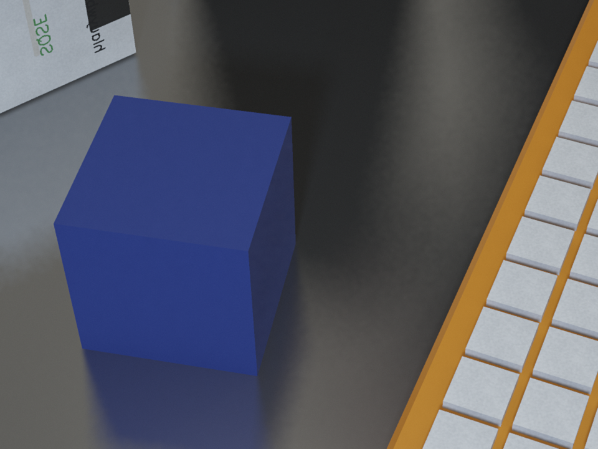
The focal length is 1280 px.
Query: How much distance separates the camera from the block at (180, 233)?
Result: 33.3 centimetres.
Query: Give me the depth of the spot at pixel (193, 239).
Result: 33.1 centimetres.
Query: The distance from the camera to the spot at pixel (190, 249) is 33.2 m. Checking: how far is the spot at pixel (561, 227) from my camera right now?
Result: 38.5 centimetres.
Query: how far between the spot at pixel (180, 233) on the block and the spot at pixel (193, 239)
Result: 0.4 centimetres.
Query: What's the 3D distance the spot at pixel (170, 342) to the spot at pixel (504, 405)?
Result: 9.5 centimetres.
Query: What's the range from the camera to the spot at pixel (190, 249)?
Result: 33.2 m can't be right. It looks like about 33.2 centimetres.
